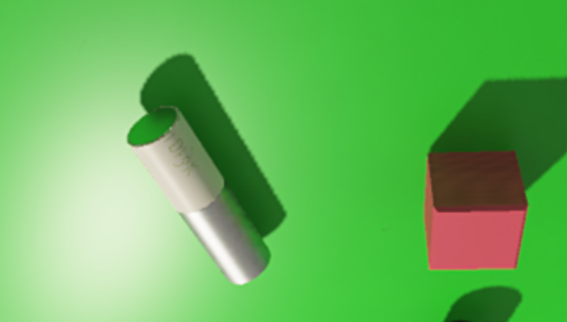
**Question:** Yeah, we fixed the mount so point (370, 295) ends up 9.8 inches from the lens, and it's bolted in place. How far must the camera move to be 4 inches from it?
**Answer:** 5.8 inches

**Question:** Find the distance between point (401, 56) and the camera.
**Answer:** about 7.5 inches

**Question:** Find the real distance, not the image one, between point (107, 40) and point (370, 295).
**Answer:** about 4.6 inches

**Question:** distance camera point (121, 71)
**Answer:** about 7.8 inches

